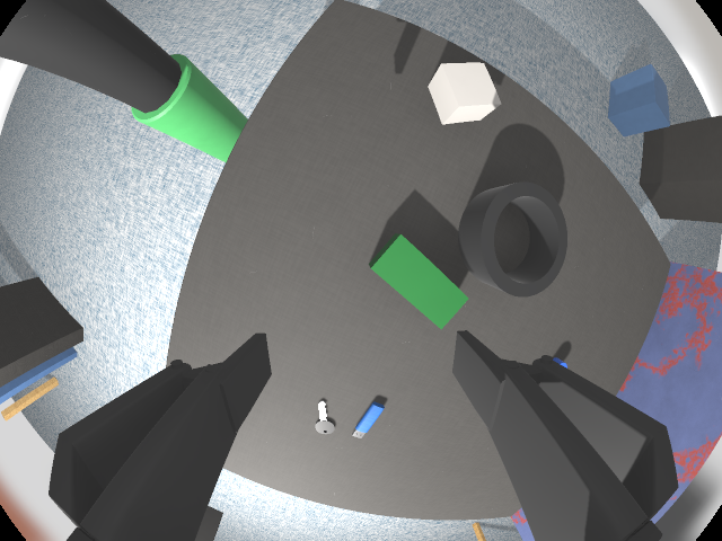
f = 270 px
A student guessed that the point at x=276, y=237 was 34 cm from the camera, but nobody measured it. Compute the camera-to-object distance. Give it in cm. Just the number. 23.7
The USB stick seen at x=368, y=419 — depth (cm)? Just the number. 26.3
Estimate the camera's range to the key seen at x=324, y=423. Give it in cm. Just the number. 26.7
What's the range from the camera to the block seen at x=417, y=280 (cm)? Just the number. 22
